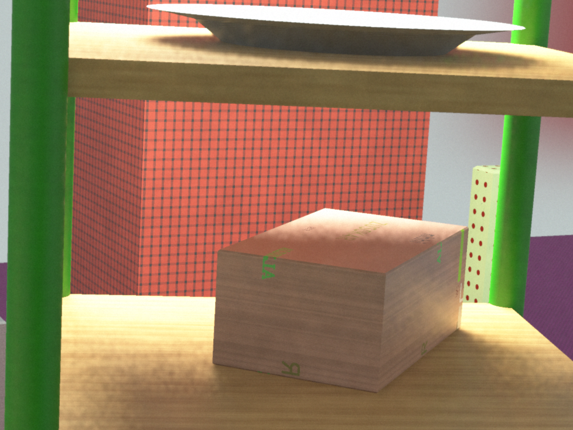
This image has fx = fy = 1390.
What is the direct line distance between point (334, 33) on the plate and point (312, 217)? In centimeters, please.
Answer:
16.9 centimeters
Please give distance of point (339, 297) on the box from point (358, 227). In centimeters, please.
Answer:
That's roughly 10.2 centimeters.
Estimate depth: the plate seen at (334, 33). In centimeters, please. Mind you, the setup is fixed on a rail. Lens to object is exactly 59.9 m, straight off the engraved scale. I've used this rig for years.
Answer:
Roughly 59.9 centimeters. The 59.9 m figure must have the wrong number or unit.
